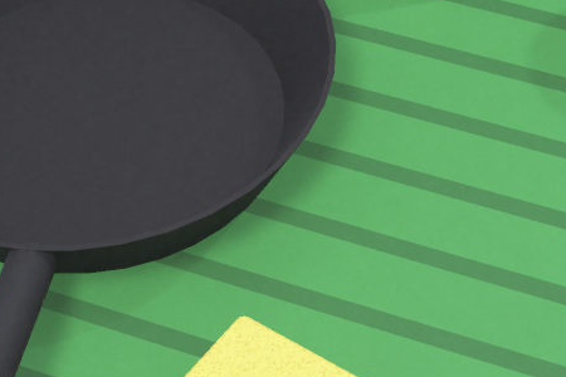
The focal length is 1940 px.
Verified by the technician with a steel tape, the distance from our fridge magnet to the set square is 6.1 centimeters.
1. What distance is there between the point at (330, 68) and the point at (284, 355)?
Somewhere around 15.6 centimeters.
